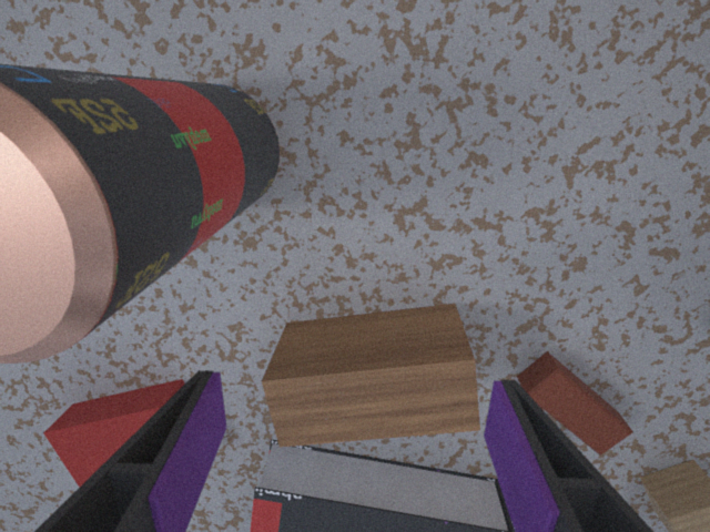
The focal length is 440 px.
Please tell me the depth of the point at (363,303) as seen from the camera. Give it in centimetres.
21.8 centimeters.
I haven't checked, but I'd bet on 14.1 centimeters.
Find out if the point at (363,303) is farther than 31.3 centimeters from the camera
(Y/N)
N.
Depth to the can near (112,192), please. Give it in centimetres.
7.3 centimeters.
